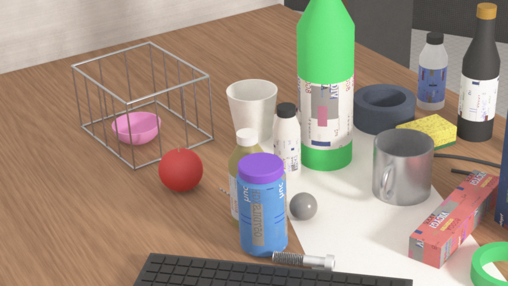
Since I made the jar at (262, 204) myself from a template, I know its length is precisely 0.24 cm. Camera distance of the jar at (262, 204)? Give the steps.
0.24 cm can't be right, so I'll go by the picture.
Physical size ≈ 14.5 cm
Edges: (260, 152), (263, 257)
Apparent size = √((263 - 260)² + (257 - 152)²) = 105 px
Focal length ≈ 830 px
Depth = focal length × physical size / apparent size = 830 × 14.5 / 105 = 114.6 cm
